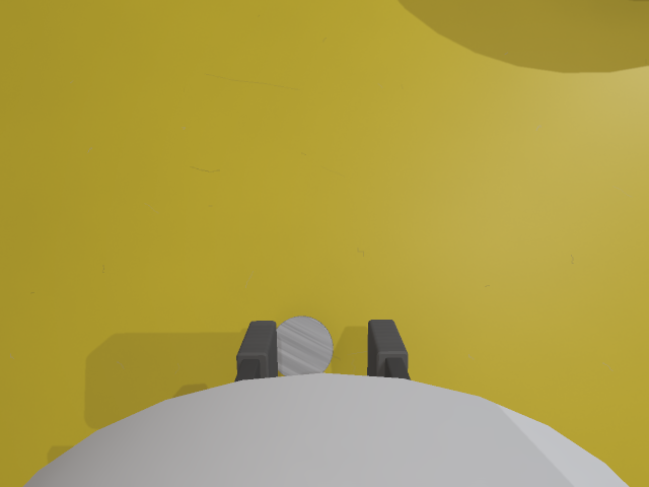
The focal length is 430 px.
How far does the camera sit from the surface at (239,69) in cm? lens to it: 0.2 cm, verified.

0.2 cm can't be right. It looks like about 17 cm.

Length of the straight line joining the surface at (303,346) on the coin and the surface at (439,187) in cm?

Approximately 7.6 cm.

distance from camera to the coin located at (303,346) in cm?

Roughly 15.4 cm from the viewpoint.

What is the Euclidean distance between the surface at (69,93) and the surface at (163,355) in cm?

Close to 11.5 cm.

